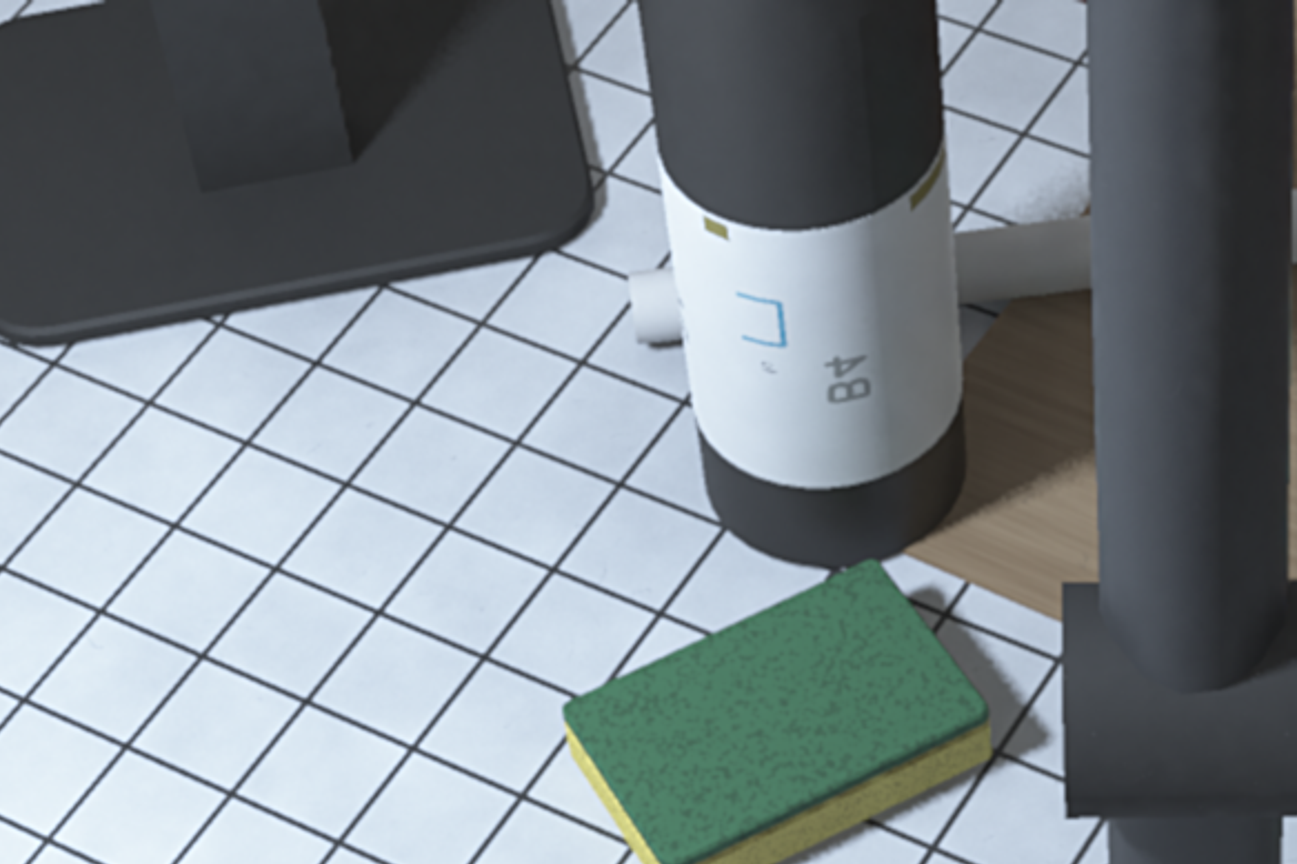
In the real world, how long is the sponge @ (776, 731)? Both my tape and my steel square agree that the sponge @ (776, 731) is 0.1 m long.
Along its longest axis, the sponge @ (776, 731) measures 0.1 m.
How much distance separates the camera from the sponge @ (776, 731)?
The depth of the sponge @ (776, 731) is 1.05 m.
